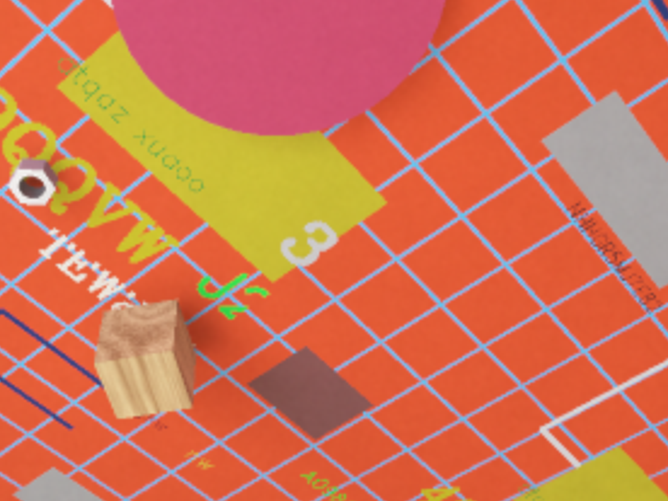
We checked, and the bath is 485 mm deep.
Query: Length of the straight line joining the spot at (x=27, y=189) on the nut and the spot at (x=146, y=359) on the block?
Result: 68 mm.
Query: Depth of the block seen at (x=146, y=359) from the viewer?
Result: 321 mm.
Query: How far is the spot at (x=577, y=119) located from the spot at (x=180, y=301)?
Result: 145 mm.
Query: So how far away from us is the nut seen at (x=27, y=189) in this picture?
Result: 308 mm.
